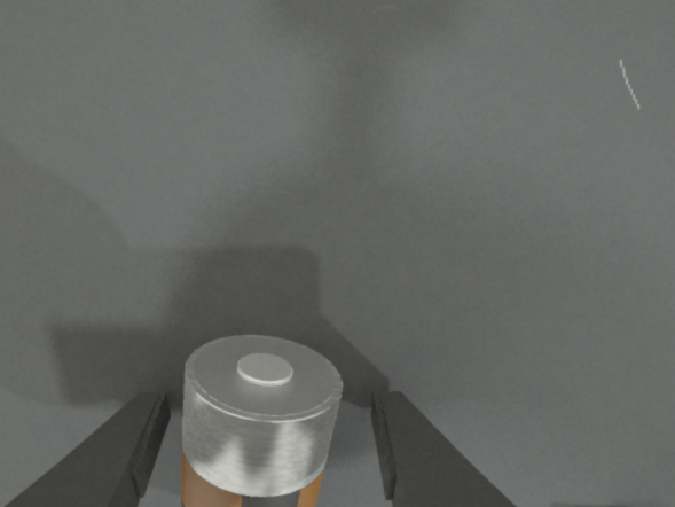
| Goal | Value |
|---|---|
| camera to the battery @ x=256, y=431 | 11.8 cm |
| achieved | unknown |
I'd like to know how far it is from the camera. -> 8.7 cm
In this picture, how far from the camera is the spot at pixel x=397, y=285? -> 11.6 cm
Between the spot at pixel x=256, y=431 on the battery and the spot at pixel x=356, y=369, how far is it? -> 4 cm
